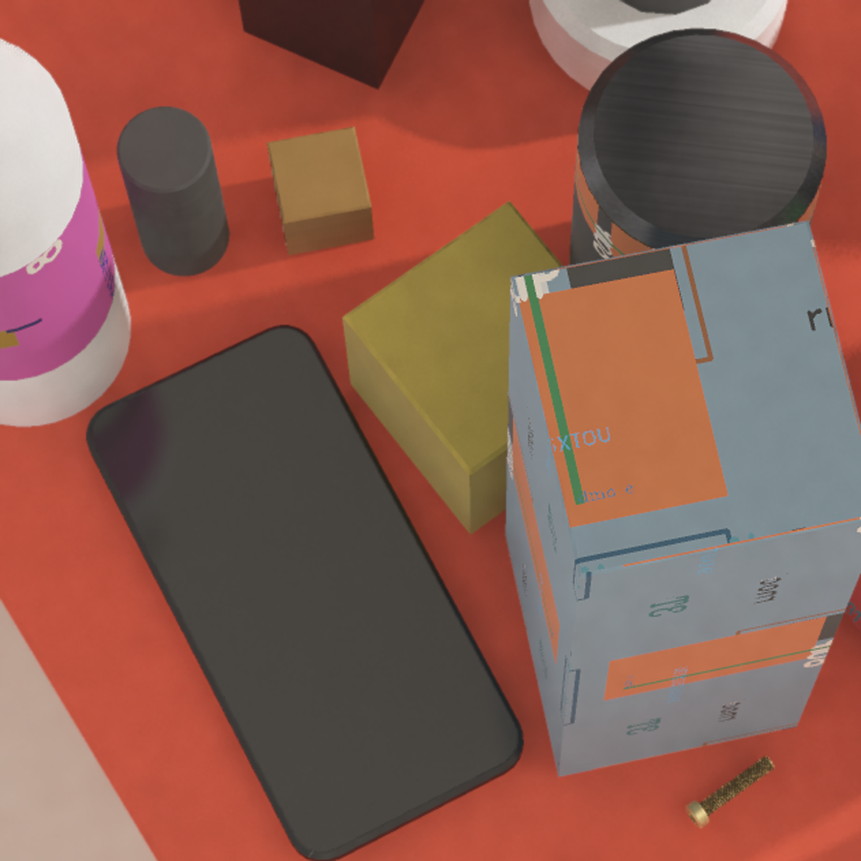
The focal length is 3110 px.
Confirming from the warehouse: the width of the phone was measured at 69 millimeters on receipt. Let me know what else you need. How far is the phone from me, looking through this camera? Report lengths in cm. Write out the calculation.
Real span ≈ 6.9 cm, as given
Edges: (191, 648), (416, 532)
Span in the image = sqrt((416 - 191)^2 + (648 - 532)^2) = 253 px
Depth = focal length * real span / span in the image = 3110 * 6.9 / 253 = 84.8 cm
